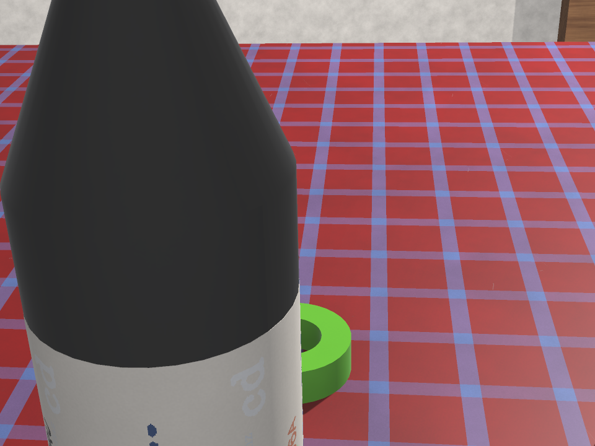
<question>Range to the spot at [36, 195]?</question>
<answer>8.1 inches</answer>
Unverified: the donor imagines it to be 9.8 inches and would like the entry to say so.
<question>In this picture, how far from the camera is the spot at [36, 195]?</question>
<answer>8.1 inches</answer>
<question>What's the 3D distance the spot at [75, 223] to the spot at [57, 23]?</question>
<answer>1.8 inches</answer>
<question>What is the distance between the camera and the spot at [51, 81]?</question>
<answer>8 inches</answer>
